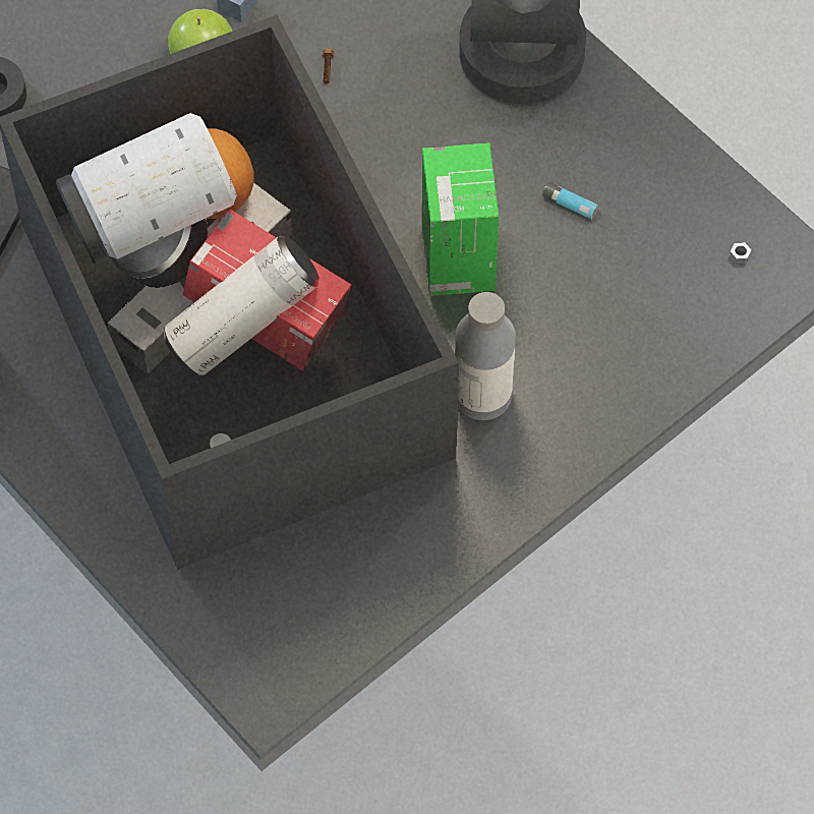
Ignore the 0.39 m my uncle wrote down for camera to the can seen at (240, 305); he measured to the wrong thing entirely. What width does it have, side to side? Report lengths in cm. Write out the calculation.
Distance: about 242.7 cm
Endpoints: (221, 282), (260, 331)
Size in the image = sqrt((260 - 221)^2 + (331 - 282)^2) = 63 px
Focal length: about 2900 px
True size = distance * size in the image / focal length = 242.7 * 63 / 2900 = 5.3 cm
